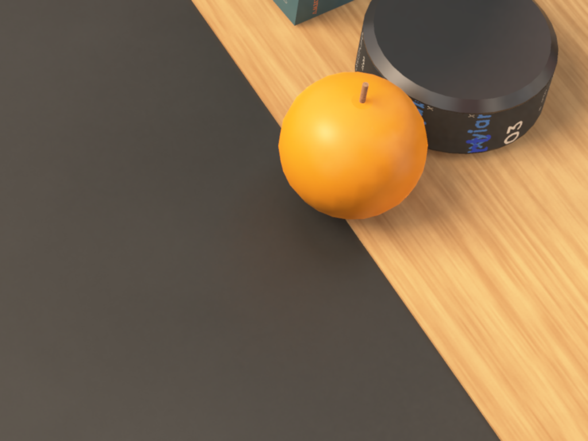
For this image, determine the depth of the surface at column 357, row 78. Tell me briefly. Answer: Approximately 809 mm.
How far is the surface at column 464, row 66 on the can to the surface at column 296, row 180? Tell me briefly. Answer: Around 93 mm, point to point.
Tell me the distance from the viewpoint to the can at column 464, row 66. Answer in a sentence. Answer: The can at column 464, row 66 sits about 845 mm away.
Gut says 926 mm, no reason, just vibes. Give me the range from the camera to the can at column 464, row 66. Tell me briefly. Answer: Around 845 mm.
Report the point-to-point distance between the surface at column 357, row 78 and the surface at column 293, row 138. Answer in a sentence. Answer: The distance is about 36 mm.
